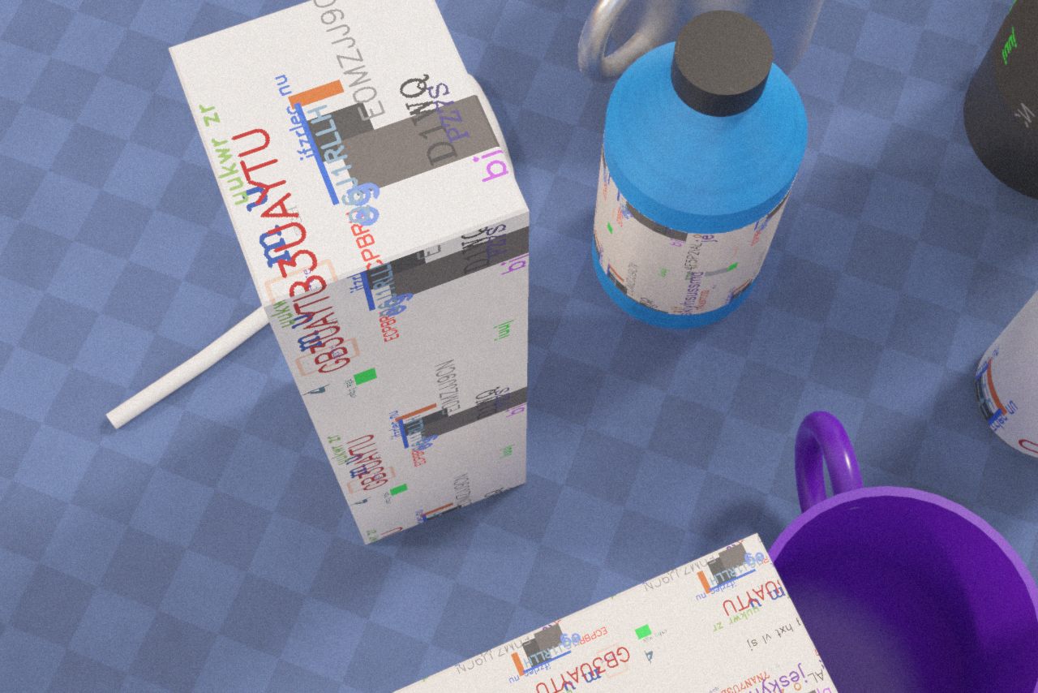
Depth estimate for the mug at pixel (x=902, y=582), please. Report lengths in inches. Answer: I'd estimate 20.5 inches.
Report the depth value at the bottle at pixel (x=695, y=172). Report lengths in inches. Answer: 18.1 inches from the camera.
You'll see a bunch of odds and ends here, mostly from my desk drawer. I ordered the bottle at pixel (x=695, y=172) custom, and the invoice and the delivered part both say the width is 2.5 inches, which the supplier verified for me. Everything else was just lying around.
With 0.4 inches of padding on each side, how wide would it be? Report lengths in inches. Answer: That comes to 3.3 inches.
